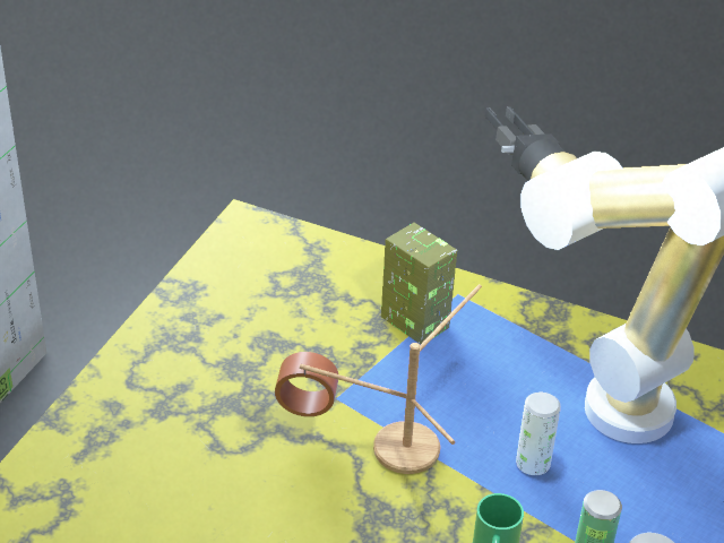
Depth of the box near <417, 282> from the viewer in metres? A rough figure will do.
About 2.3 metres from the camera.
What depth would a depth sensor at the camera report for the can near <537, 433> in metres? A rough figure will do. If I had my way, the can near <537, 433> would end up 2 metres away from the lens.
About 2.1 metres from the camera.
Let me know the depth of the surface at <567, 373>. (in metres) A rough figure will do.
About 2.3 metres.
